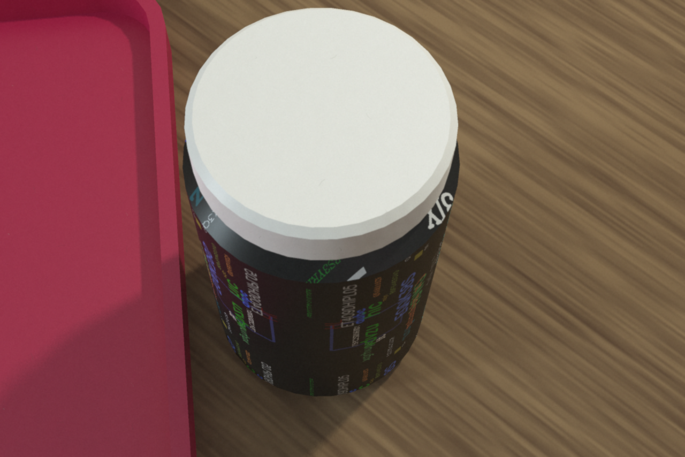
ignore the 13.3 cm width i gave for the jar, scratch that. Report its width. 6.4 cm
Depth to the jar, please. 21.2 cm
